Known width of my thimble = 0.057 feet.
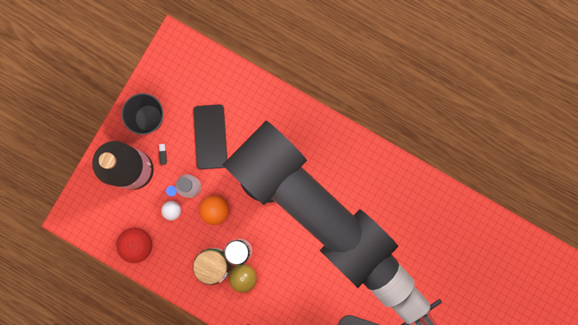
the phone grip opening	0.2 feet
